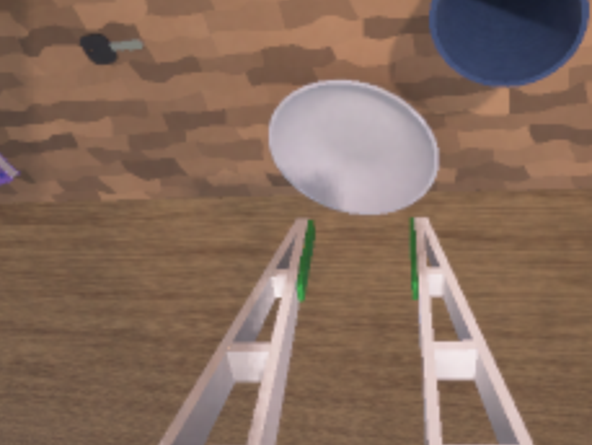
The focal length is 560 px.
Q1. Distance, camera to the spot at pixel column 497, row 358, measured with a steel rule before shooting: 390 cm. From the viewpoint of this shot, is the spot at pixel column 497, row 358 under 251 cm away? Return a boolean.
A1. False

